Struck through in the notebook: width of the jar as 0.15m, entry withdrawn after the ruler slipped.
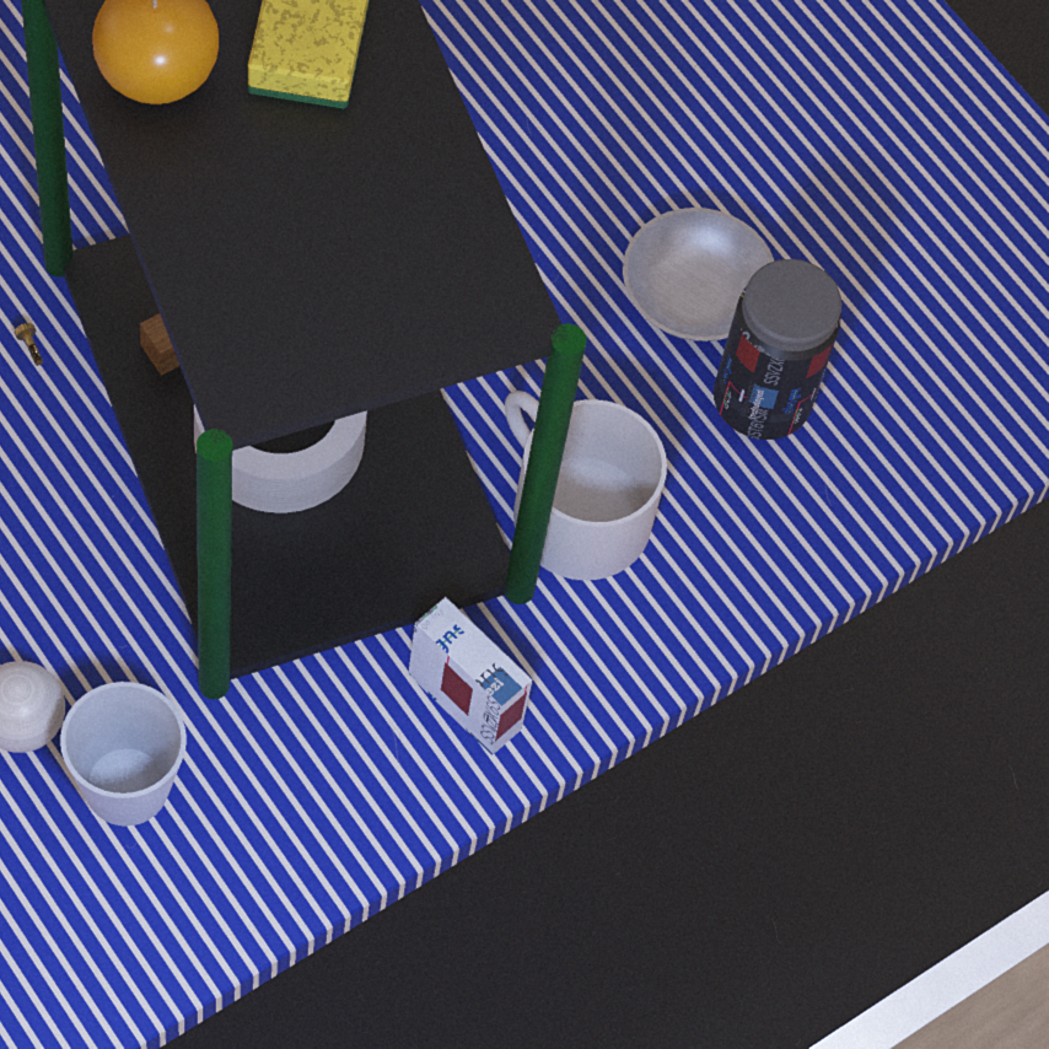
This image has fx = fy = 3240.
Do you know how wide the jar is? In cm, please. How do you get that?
Distance: about 205.4 cm
Endpoints: (728, 333), (825, 365)
Span in pixels = sqrt((825 - 728)^2 + (365 - 333)^2) = 102 px
True span = distance * span in pixels / focal length = 205.4 * 102 / 3240 = 6.5 cm
